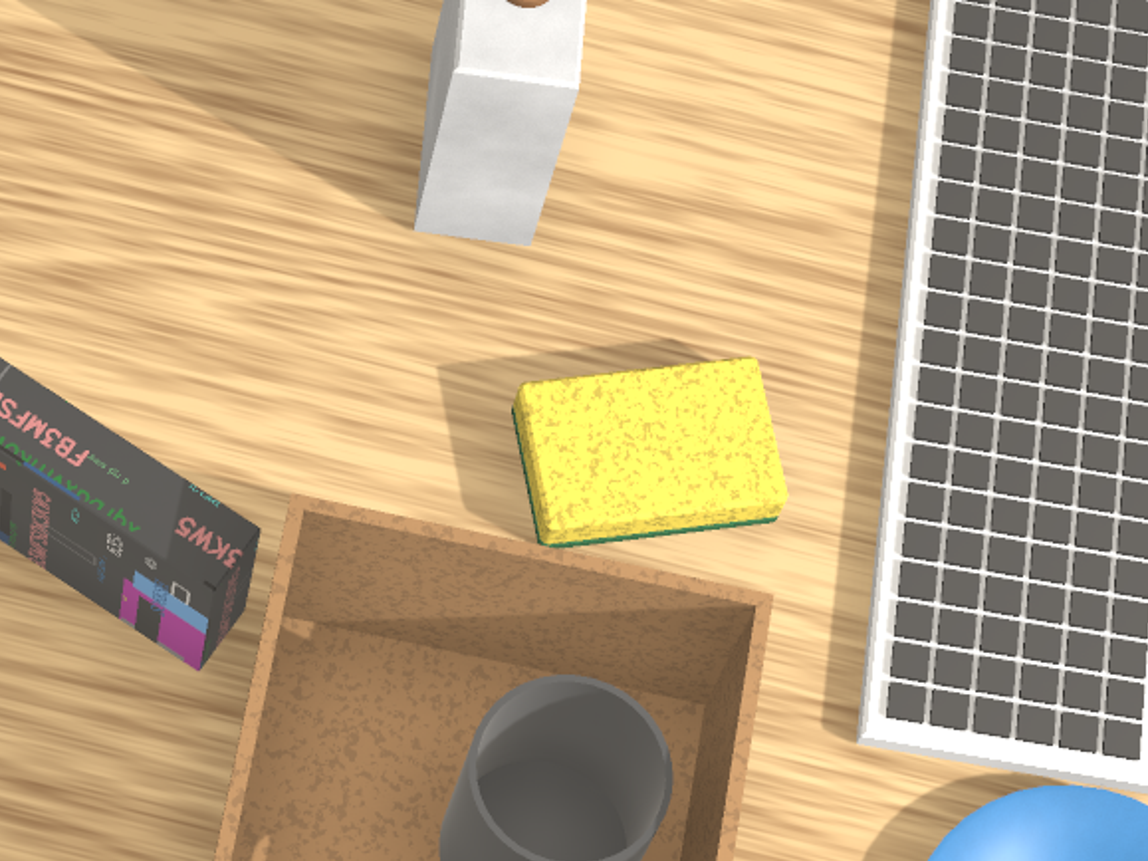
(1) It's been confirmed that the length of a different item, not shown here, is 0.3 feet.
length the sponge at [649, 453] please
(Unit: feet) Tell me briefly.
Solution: 0.4 feet or so.
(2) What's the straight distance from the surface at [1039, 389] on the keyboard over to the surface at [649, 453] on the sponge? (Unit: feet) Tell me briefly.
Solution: About 0.6 feet.
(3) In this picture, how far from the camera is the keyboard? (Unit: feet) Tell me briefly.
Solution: The camera is 5.9 feet from the keyboard.
